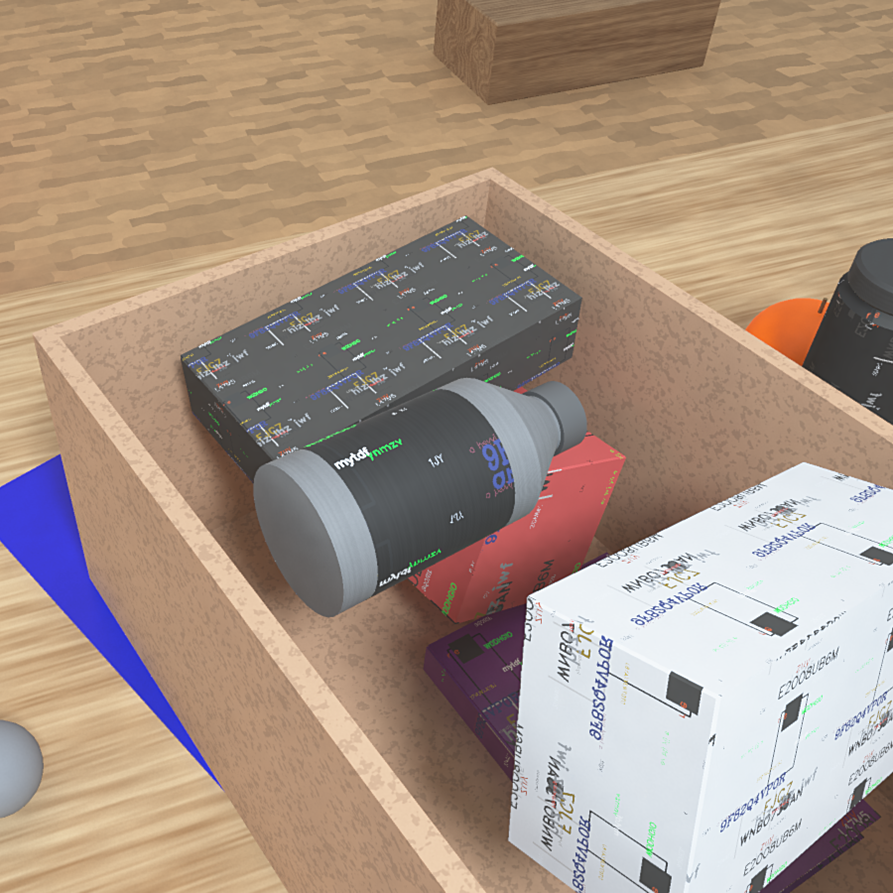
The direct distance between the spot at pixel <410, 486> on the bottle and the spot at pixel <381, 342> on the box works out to 4.5 inches.
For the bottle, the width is 2.4 inches.
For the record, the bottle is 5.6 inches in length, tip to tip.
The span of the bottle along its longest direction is 5.6 inches.
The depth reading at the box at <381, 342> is 18.5 inches.
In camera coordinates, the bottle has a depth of 14.8 inches.
